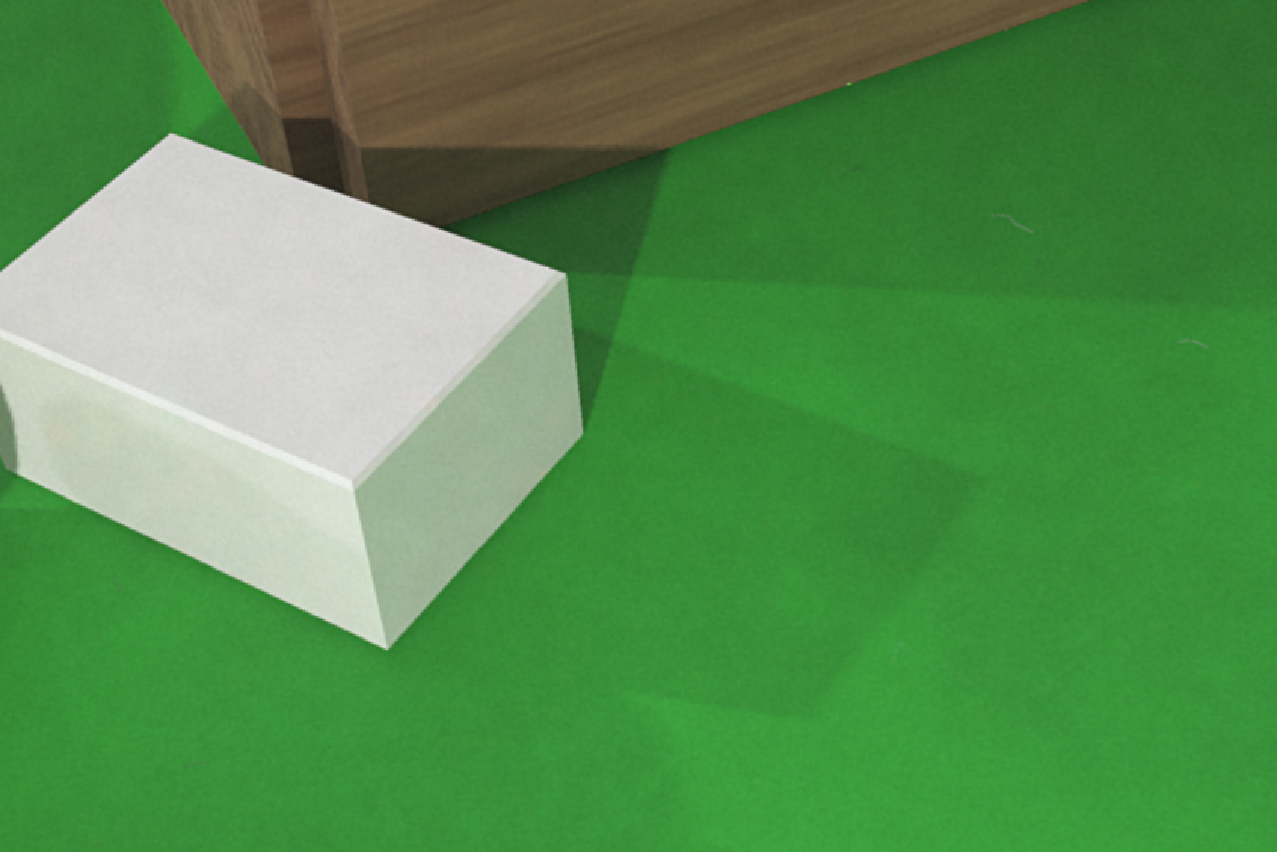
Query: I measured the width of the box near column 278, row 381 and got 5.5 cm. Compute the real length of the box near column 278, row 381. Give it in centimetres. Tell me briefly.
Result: Along its longest axis, the box near column 278, row 381 measures 7.9 cm.
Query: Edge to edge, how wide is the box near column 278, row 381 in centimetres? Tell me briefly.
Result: Edge to edge, the box near column 278, row 381 spans 5.5 cm.
